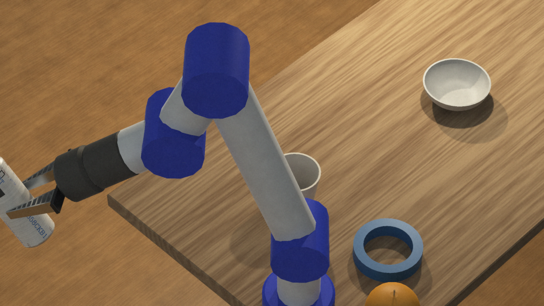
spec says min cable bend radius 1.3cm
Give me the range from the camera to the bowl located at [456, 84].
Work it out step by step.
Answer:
True size: about 11.3 cm
Opposite edges: (423, 84), (491, 84)
Size in the image = 491 - 423 = 68 px
Focal length: about 1510 px
Distance from the camera = focal length * true size / size in the image = 1510 * 11.3 / 68 = 250.9 cm
